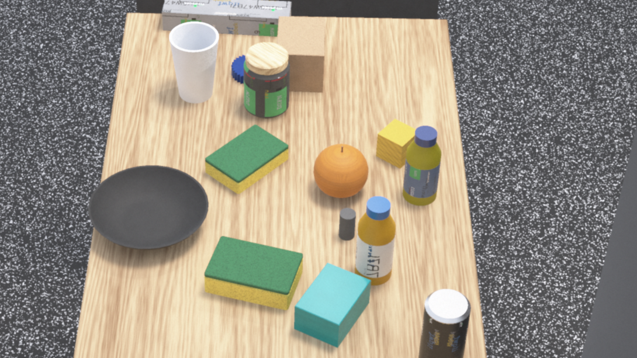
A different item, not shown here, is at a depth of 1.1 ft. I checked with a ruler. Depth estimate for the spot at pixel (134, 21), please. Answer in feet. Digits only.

7.4

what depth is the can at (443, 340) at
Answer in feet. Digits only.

5.5

